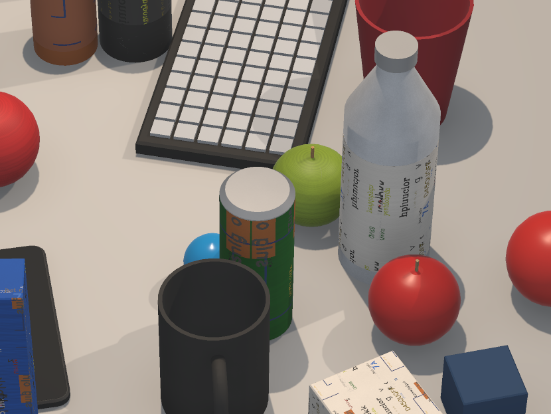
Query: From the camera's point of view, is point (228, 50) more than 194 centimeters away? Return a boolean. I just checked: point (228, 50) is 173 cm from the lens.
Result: False
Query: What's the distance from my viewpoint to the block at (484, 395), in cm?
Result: 147 centimeters.
